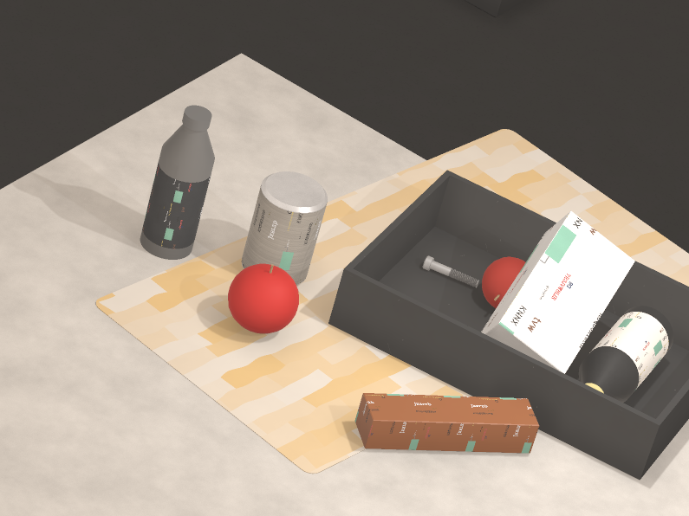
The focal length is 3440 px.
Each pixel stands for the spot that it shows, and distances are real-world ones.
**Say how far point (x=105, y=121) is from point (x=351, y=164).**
1.4 m

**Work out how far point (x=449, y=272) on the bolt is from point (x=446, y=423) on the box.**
0.3 m

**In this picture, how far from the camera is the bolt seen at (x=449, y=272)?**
3.8 m

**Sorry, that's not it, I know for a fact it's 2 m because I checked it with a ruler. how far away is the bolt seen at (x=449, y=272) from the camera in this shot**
2 m

